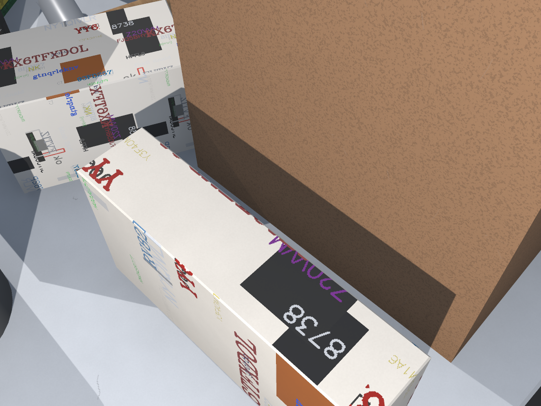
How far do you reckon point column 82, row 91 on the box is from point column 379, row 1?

About 202 millimeters

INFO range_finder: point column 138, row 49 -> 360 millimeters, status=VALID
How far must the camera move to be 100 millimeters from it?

260 millimeters

